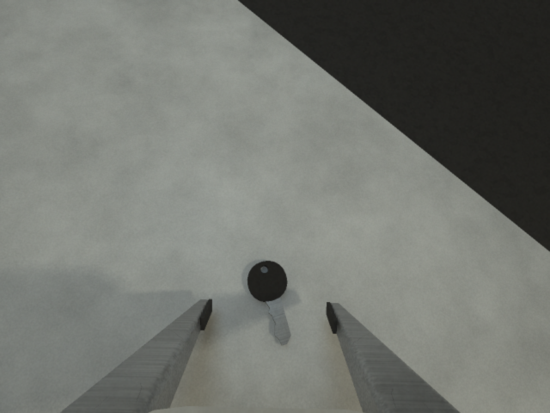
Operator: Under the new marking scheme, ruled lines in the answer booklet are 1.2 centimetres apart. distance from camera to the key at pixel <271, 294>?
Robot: 14.5 centimetres.
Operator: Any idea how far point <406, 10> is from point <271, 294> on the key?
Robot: 28.5 centimetres.
